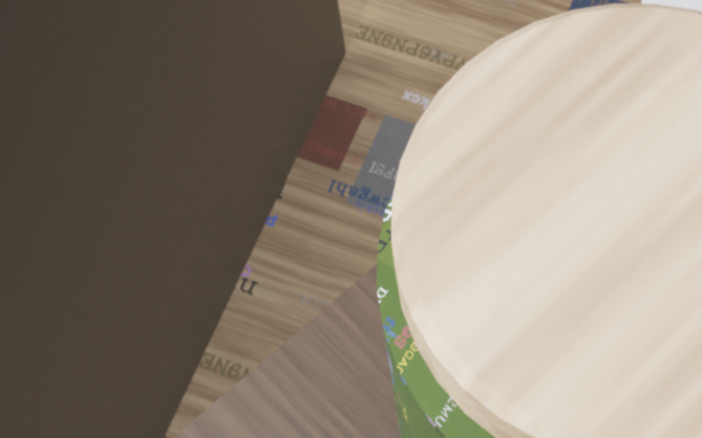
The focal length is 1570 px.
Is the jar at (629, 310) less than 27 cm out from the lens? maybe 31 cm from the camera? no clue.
yep
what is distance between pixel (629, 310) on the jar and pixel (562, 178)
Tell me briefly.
I'd say 2 cm.
